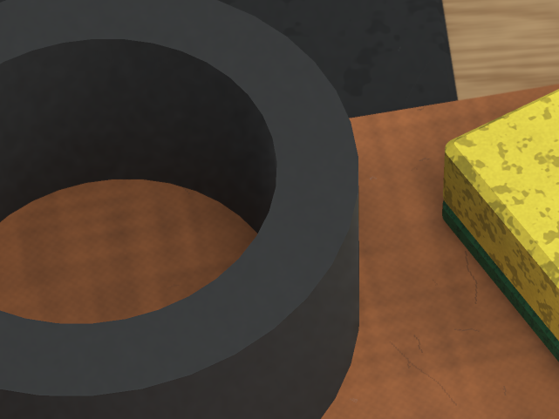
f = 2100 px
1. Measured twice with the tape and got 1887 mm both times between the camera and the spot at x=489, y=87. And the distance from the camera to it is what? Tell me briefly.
The camera is 1887 mm from the spot at x=489, y=87.
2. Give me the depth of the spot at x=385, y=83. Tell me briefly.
The depth is 550 mm.
